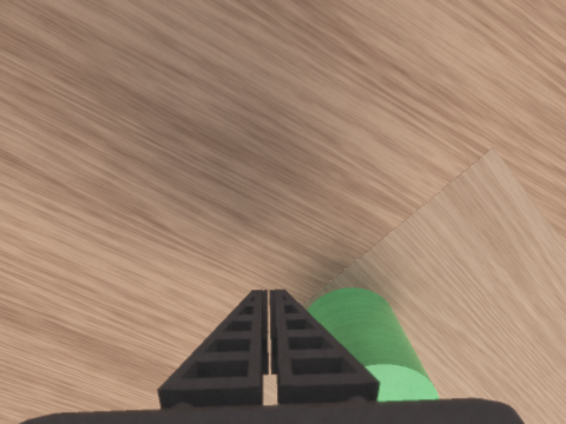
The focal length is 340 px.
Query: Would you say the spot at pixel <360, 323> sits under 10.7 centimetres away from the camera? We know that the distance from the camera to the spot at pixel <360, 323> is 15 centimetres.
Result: No.
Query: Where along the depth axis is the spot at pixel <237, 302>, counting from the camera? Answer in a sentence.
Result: Measured from the camera, the spot at pixel <237, 302> is 17.7 centimetres away.
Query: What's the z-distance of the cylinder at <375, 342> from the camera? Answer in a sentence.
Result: The depth of the cylinder at <375, 342> is 13.9 centimetres.
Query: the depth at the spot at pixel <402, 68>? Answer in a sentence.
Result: The distance between the lens and the spot at pixel <402, 68> is 14.1 centimetres.
